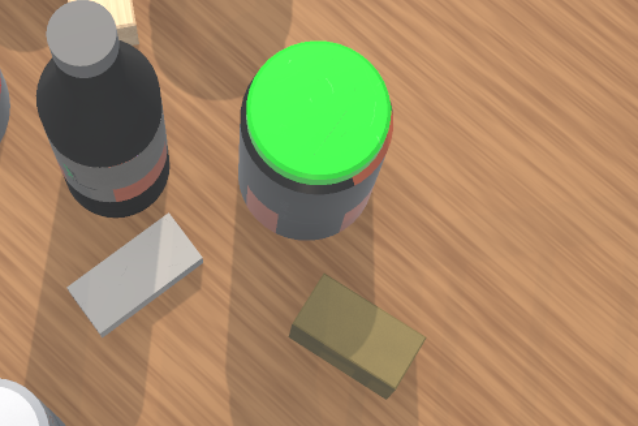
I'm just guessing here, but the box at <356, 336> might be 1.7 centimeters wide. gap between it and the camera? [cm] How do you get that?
True span ≈ 6.1 cm
Opposite edges: (305, 304), (406, 368)
Span in the image = √((406 − 305)² + (368 − 304)²) = 120 px
Focal length ≈ 1570 px
Distance = focal length × true span / span in the image = 1570 × 6.1 / 120 = 79.8 cm
